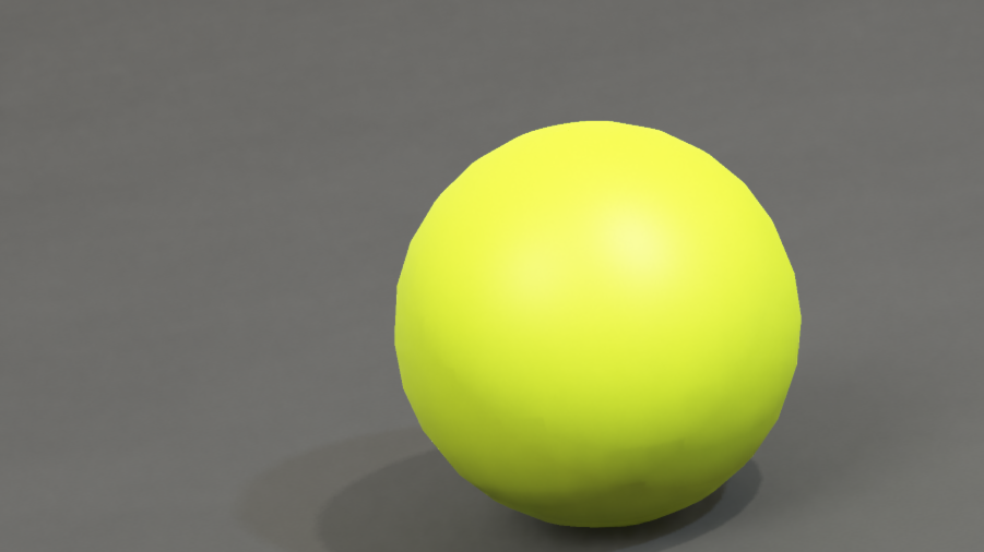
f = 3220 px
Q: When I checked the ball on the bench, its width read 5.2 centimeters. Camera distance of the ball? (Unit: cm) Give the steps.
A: Actual size = 5.2 cm (as stated)
Endpoints: (395, 313), (799, 334)
Size in the image = √((799 − 395)² + (334 − 313)²) = 405 px
Depth = focal length × actual size ÷ size in the image = 3220 × 5.2 ÷ 405 = 41.3 cm
